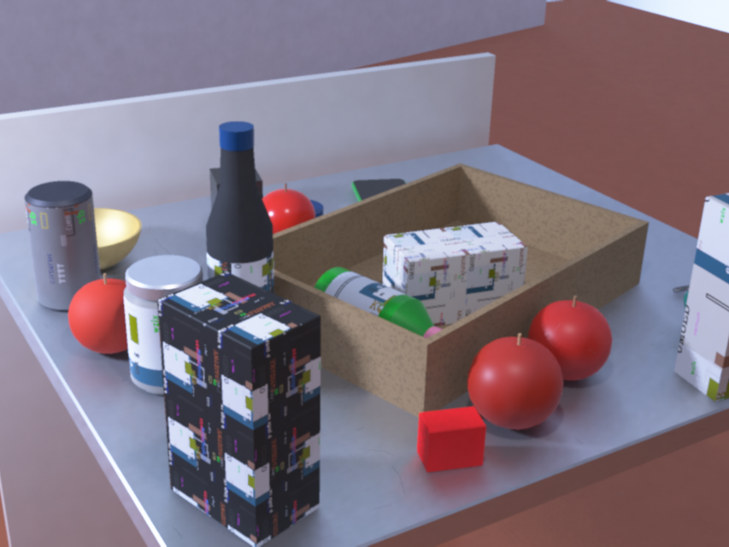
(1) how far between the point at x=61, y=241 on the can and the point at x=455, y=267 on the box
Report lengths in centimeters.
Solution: 39.1
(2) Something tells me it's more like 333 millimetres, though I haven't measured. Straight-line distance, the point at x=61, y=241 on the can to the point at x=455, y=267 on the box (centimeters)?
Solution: 39.1
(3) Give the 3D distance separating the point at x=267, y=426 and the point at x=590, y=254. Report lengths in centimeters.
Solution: 46.1
